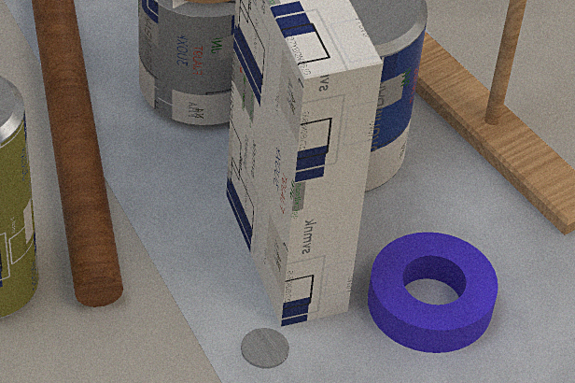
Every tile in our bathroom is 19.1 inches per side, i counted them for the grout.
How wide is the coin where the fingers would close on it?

0.9 inches wide.

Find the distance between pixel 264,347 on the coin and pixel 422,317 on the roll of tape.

roughly 3.1 inches

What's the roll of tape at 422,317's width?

Around 2.5 inches across.

